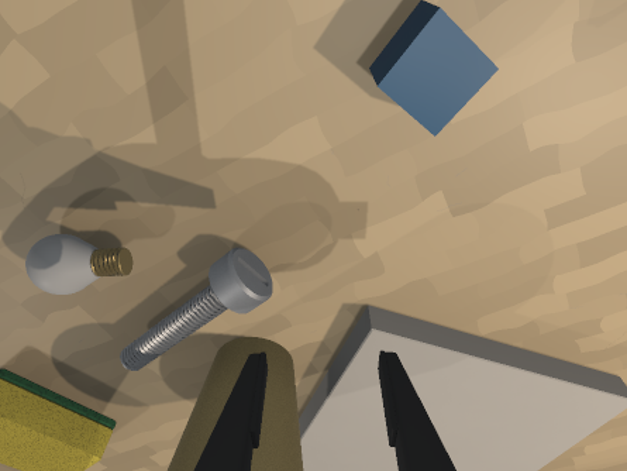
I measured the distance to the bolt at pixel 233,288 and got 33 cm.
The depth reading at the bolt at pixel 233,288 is 33 cm.
